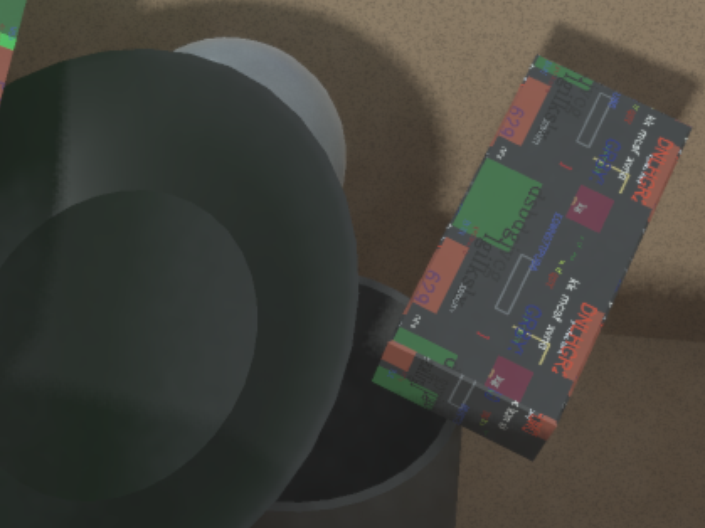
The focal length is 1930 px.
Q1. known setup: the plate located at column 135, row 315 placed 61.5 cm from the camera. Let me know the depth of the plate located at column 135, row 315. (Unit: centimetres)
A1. 61.5 cm

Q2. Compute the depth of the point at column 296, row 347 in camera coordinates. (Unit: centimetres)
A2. 57.8 cm

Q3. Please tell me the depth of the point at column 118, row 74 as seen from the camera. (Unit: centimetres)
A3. 62.8 cm

